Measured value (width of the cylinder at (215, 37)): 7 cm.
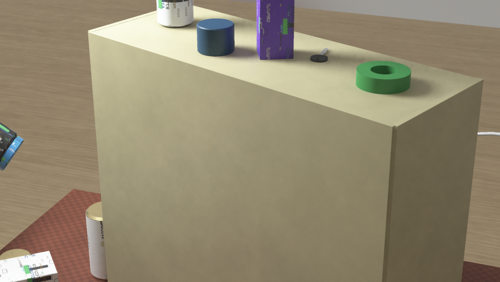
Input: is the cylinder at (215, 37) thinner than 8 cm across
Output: Yes
